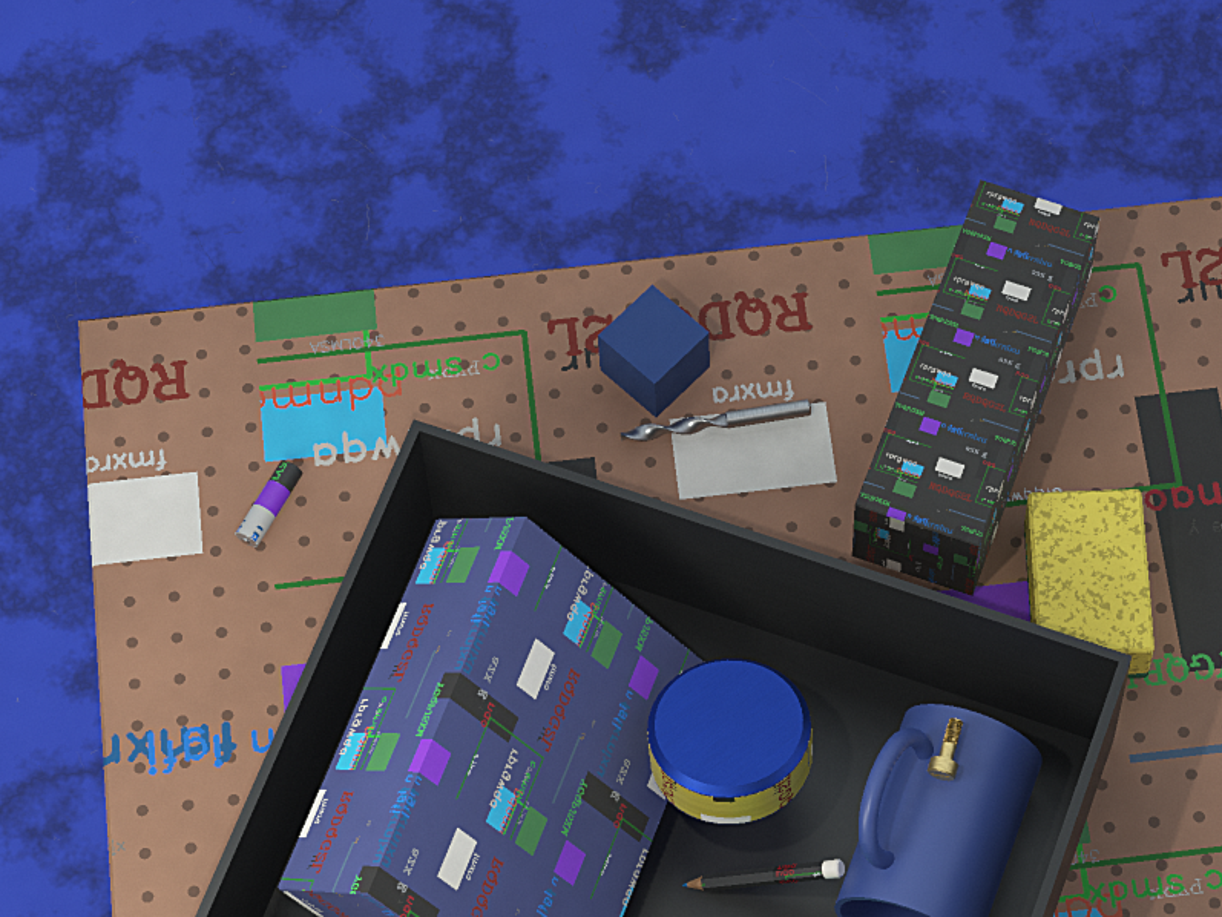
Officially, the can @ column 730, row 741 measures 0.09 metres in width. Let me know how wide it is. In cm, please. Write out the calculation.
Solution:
True size = 9.0 cm, as given
There's nothing to calculate: the width is 9.0 cm.
